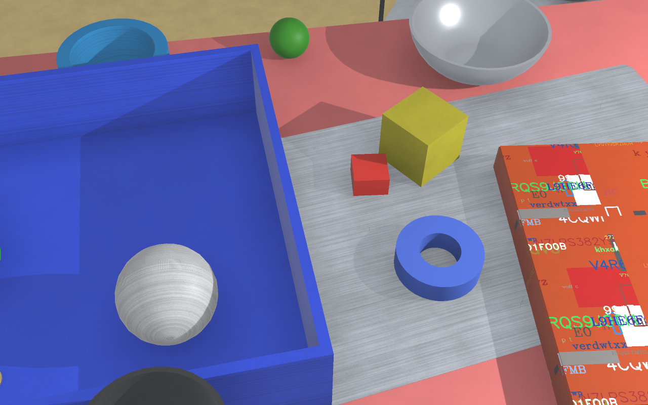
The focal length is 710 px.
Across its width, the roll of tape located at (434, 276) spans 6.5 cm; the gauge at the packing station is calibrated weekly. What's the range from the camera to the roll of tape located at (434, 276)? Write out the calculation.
Physical span ≈ 6.5 cm (from the question)
Edge pixels: (395, 252), (483, 264)
Span in pixels = √((483 - 395)² + (264 - 252)²) = 89 px
Distance from the camera = focal length × physical span / span in pixels = 710 × 6.5 / 89 = 51.9 cm
